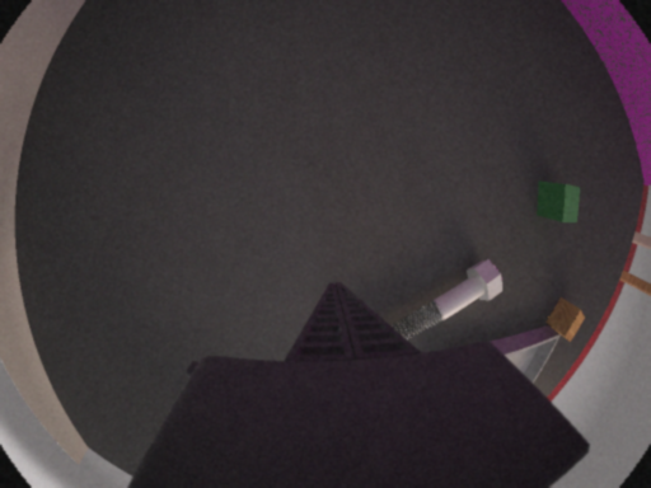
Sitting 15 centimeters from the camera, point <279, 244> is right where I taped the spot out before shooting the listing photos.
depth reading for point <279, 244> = 15 centimeters
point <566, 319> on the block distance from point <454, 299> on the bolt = 21 centimeters
